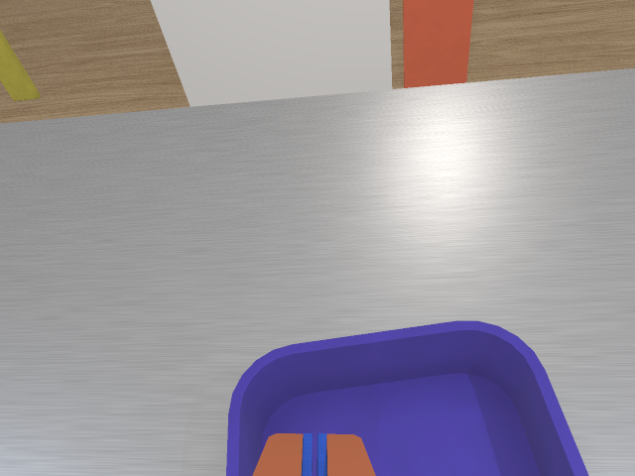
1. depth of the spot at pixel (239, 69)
roughly 211.2 centimeters
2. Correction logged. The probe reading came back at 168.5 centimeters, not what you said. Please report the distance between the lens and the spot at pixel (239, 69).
168.5 centimeters
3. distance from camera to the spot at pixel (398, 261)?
roughly 38.5 centimeters
